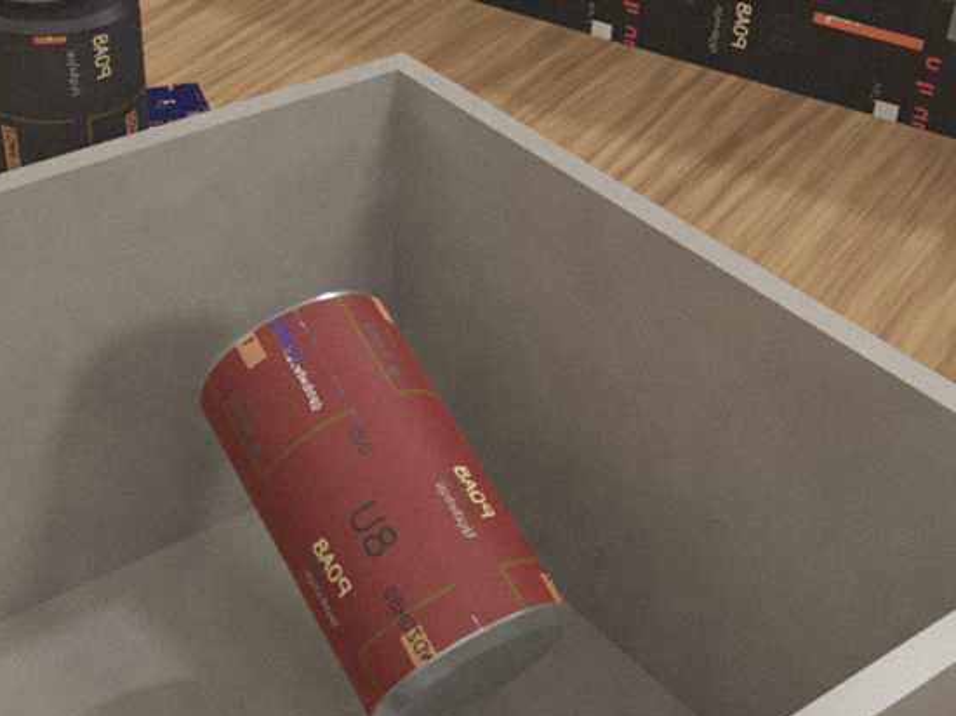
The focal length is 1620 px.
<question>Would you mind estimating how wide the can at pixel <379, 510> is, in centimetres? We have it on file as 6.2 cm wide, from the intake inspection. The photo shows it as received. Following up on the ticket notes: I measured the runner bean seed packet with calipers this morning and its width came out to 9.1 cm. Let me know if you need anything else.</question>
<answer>The width of the can at pixel <379, 510> is 6.2 centimetres.</answer>
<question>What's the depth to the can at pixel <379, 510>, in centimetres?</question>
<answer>Measured from the camera, the can at pixel <379, 510> is 44.2 centimetres away.</answer>
